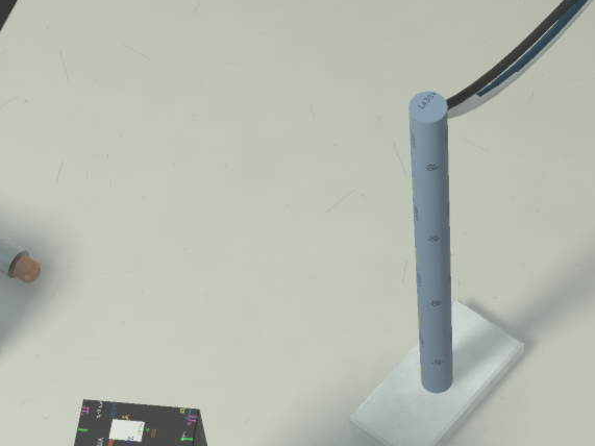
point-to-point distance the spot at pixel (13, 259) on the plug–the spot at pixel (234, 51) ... 23 cm
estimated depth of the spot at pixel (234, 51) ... 163 cm
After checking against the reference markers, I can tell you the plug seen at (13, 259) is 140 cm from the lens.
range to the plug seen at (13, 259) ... 140 cm
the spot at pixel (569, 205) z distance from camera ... 142 cm
